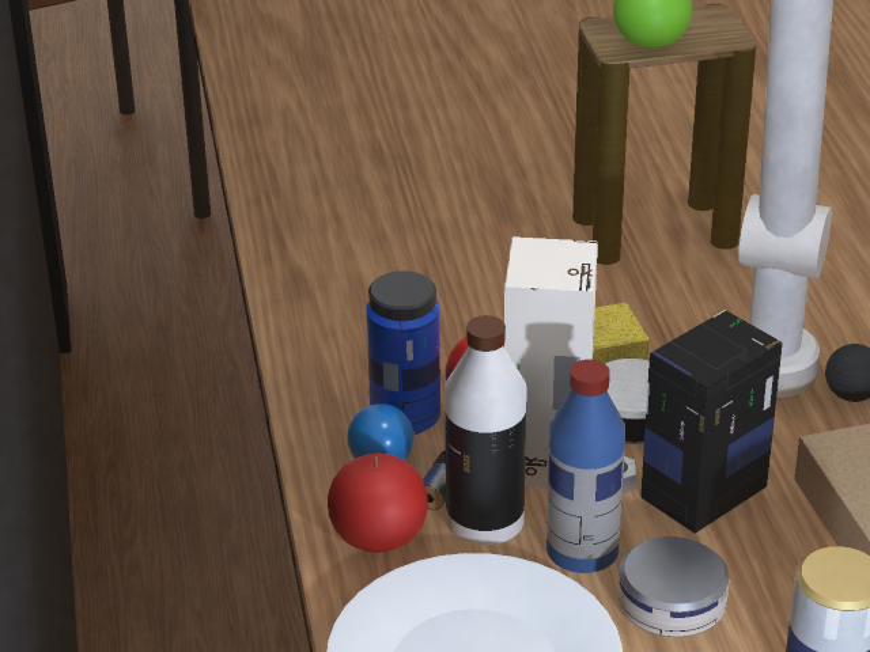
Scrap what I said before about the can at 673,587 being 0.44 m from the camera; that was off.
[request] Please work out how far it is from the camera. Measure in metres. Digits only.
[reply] 1.57
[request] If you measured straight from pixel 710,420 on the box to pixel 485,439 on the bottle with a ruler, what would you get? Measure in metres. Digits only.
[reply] 0.18
